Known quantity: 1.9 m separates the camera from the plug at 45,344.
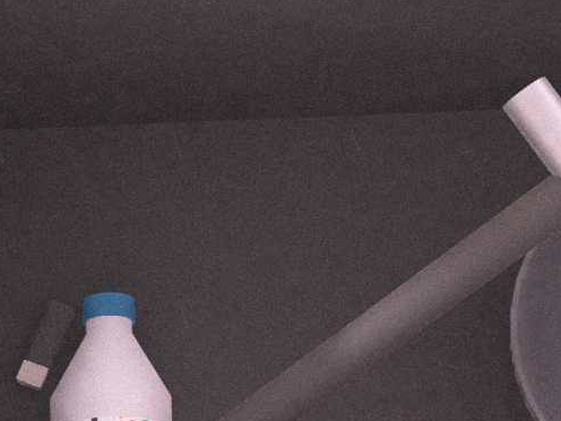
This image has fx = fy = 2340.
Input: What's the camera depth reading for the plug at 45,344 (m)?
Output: 1.9 m
